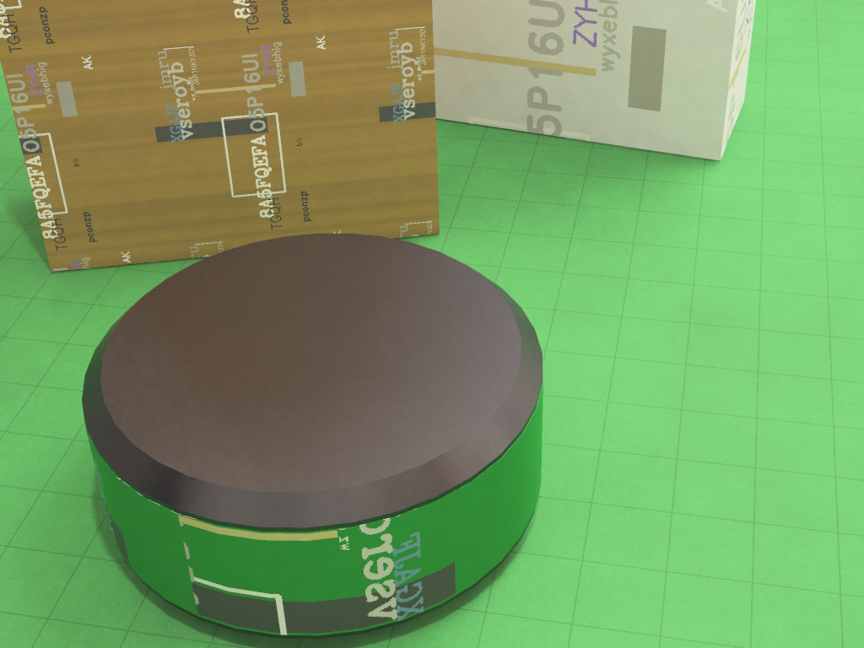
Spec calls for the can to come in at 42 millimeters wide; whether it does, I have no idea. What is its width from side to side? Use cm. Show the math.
Depth ≈ 24.2 cm
Endpoints: (88, 435), (542, 435)
Span in pixels = 542 - 88 = 454 px
Focal length ≈ 1360 px
True span = depth * span in pixels / focal length = 24.2 * 454 / 1360 = 8.1 cm
